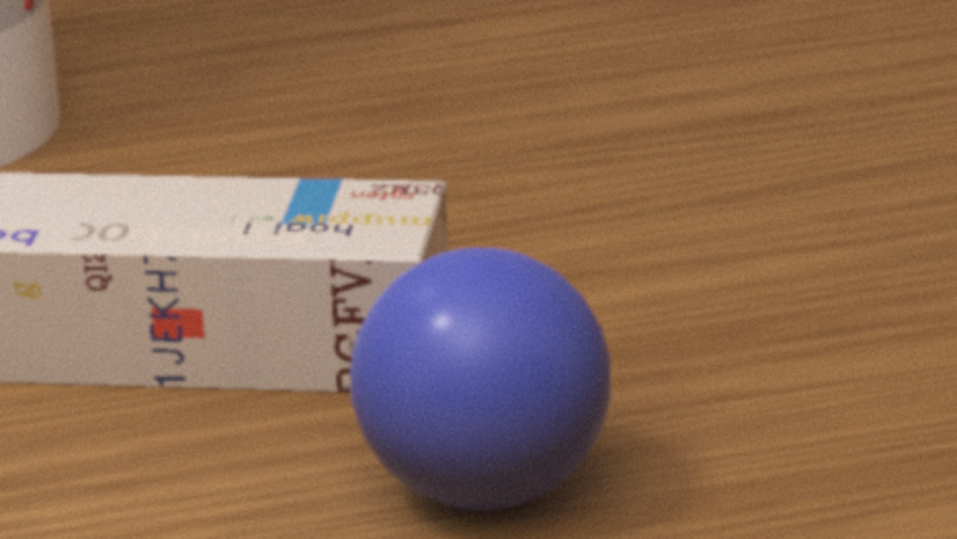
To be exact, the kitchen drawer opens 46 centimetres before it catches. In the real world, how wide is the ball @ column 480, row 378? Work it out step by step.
Depth ~ 75.1 cm
Endpoints: (351, 379), (609, 379)
Size in the image = 609 - 351 = 258 px
Focal length ~ 3300 px
True size = depth * size in the image / focal length = 75.1 * 258 / 3300 = 5.9 cm
